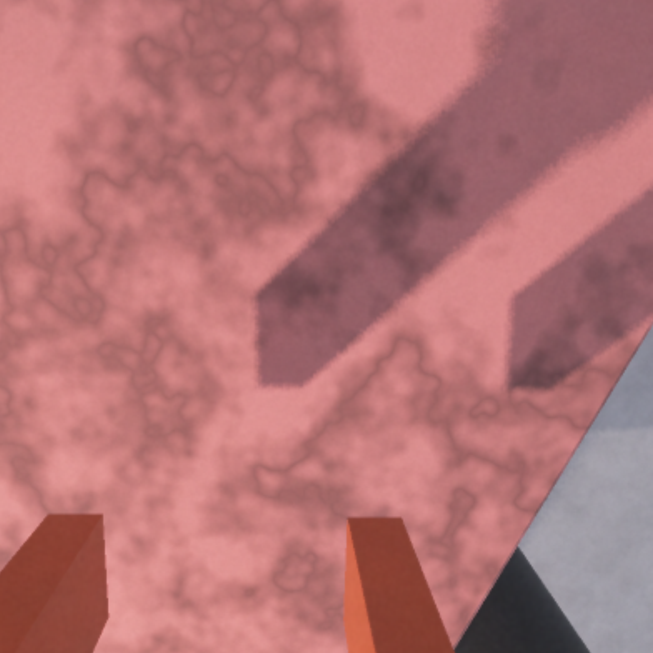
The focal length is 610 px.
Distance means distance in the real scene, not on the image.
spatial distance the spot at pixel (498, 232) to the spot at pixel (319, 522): 3in
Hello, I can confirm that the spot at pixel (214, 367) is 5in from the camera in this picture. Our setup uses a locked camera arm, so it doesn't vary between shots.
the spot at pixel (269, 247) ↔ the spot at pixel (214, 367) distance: 1in
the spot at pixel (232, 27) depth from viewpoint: 5in
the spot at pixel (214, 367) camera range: 5in
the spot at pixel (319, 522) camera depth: 5in
